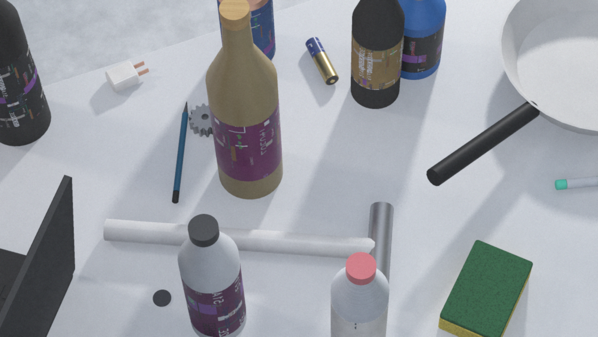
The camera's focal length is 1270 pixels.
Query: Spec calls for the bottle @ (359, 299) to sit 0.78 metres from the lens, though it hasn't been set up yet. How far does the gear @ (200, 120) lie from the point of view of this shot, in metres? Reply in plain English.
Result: Somewhere near 1.52 metres.
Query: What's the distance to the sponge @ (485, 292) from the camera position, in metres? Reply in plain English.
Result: It's roughly 1.37 metres from the lens.
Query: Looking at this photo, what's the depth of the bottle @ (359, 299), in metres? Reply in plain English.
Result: 1.25 metres.
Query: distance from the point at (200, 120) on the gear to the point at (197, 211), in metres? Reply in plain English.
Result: Around 0.12 metres.
